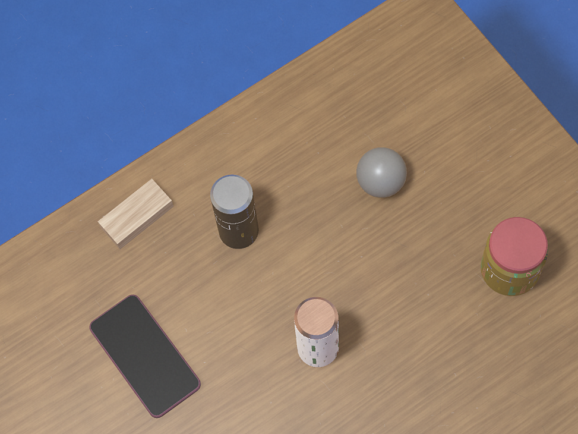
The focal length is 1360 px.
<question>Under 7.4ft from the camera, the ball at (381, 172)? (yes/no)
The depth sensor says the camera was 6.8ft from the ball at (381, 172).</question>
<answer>yes</answer>
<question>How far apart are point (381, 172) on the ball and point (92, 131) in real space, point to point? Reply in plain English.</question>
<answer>I get 3.5ft.</answer>
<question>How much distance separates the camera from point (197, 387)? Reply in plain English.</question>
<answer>Depth: 6.7ft.</answer>
